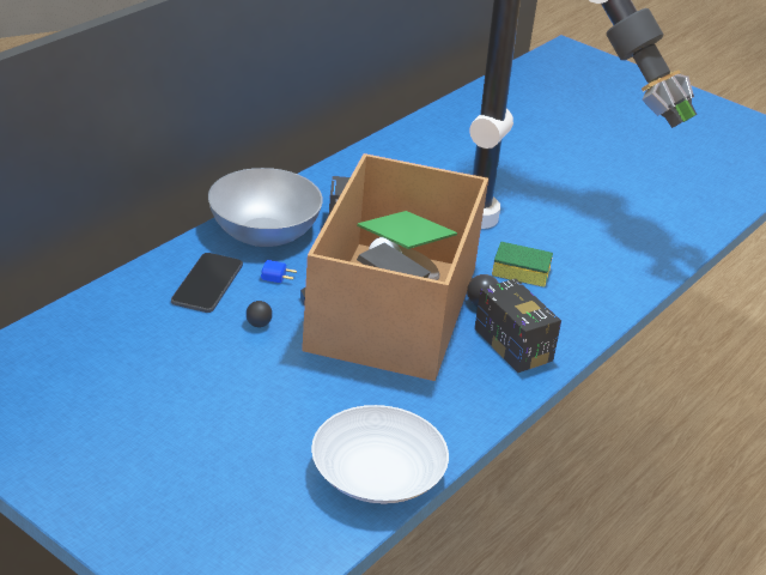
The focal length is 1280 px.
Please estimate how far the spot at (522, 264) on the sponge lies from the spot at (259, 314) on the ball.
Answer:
My estimate is 0.44 meters.
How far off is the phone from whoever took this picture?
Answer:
Estimated at 1.97 meters.
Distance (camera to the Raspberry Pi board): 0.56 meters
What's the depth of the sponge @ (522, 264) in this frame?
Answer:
About 2.04 meters.
